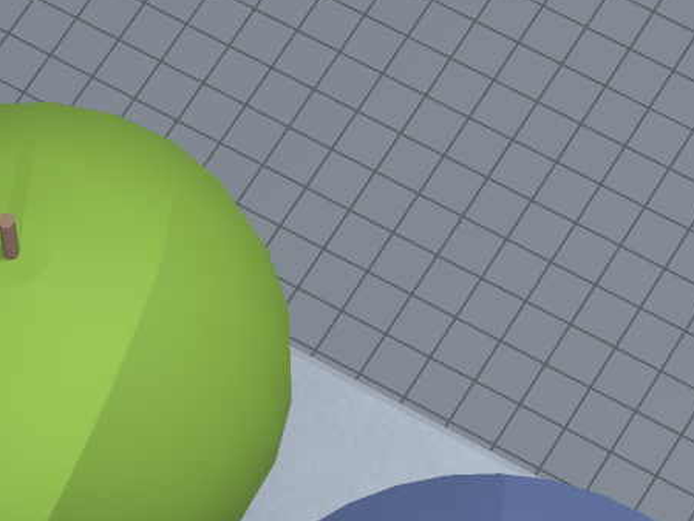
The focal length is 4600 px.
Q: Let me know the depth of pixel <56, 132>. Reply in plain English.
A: I'd estimate 696 mm.
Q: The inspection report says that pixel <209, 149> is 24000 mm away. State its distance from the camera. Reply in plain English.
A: About 1481 mm, going by the photo. Is 24000 mm a typo?
